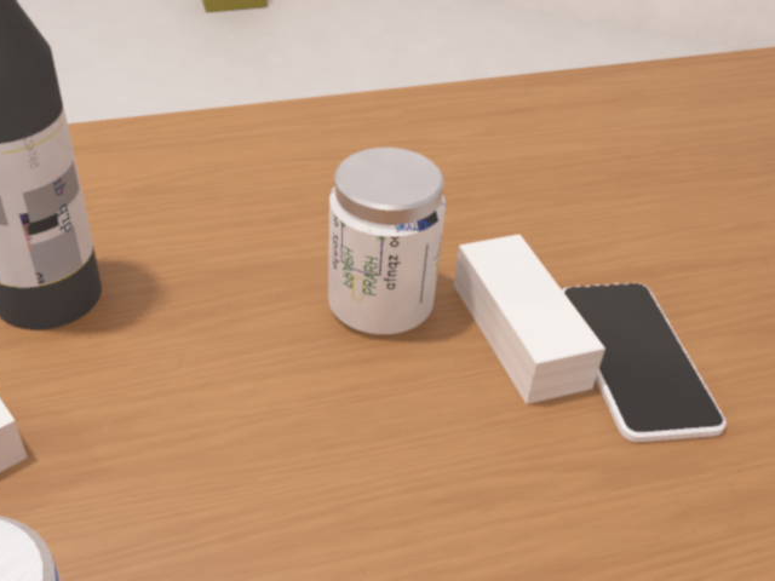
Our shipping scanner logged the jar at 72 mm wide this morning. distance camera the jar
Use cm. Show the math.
Real size = 7.2 cm, as given
Opposite edges: (330, 239), (440, 241)
Size in the image = √((440 − 330)² + (241 − 239)²) = 110 px
Focal length ≈ 860 px
Distance = focal length × real size / size in the image = 860 × 7.2 / 110 = 56.3 cm
